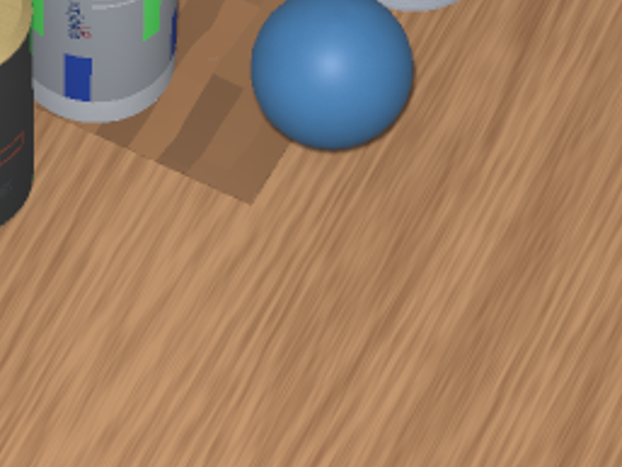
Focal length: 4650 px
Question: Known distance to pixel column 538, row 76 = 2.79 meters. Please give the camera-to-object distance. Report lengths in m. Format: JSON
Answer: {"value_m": 2.79}

